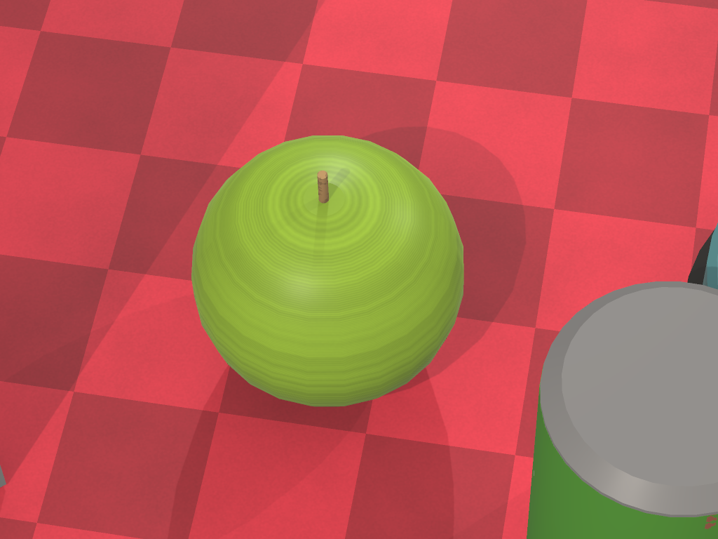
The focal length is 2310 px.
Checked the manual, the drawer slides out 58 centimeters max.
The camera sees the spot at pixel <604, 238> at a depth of 63 centimeters.
